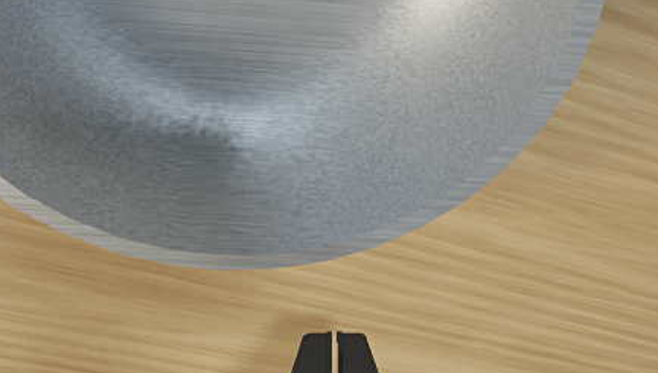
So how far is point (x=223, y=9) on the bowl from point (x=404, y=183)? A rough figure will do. 4 cm
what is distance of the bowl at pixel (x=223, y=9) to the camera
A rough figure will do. 12 cm
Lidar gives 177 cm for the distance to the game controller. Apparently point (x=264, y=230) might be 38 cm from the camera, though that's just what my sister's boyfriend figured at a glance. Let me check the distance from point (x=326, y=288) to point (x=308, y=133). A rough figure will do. 4 cm
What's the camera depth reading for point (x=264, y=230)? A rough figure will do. 13 cm
